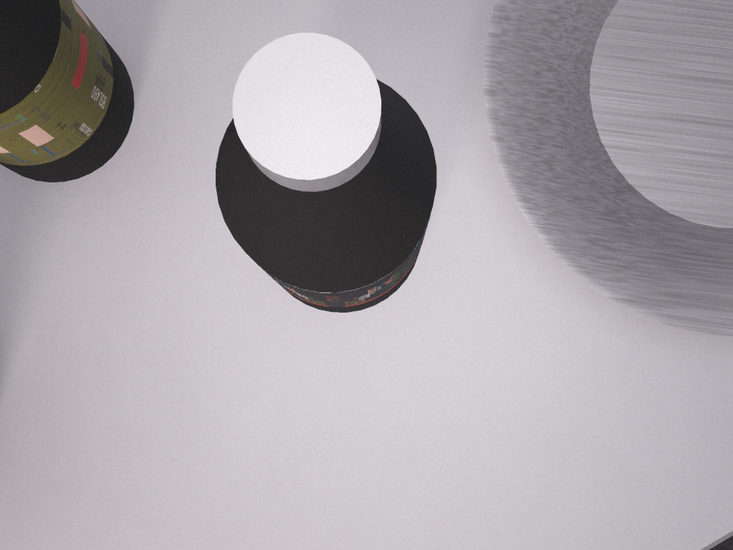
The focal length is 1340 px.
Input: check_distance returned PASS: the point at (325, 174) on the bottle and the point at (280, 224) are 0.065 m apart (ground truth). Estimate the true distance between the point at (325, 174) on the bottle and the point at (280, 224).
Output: No need to estimate: it's 0.065 m.
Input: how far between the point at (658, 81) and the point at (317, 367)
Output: It comes to 0.166 m.
